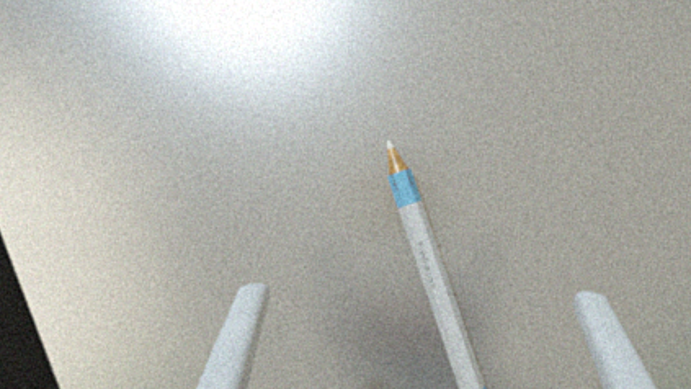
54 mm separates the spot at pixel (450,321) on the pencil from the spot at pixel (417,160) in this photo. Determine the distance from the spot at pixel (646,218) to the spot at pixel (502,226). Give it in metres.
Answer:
0.048 meters
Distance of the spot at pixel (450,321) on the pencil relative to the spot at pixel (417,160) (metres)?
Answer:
0.054 meters
